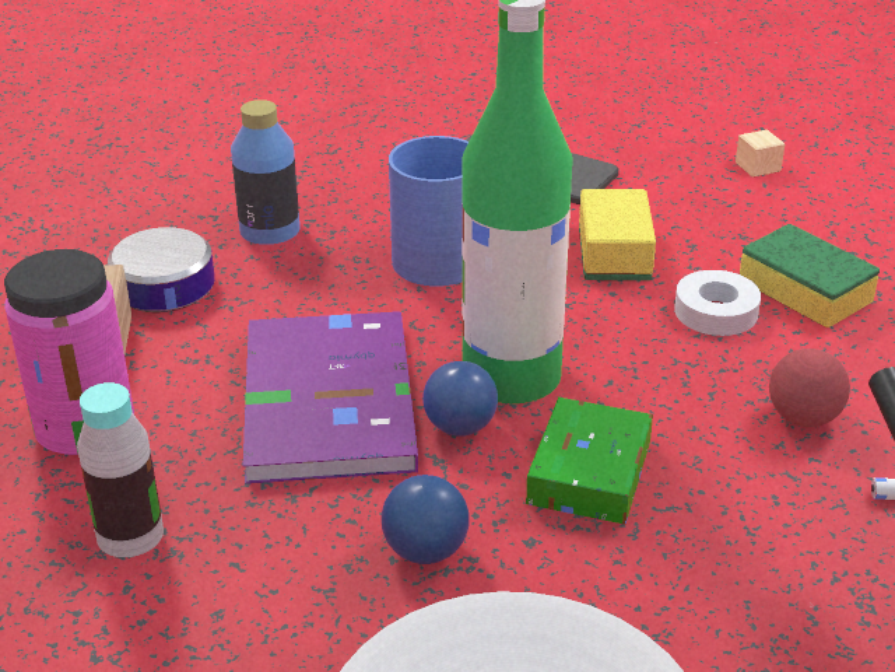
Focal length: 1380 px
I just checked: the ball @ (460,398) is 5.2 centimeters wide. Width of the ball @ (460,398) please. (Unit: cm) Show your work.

Physical span: about 5.2 cm (from the question)
There's nothing to calculate: the width is 5.2 cm.
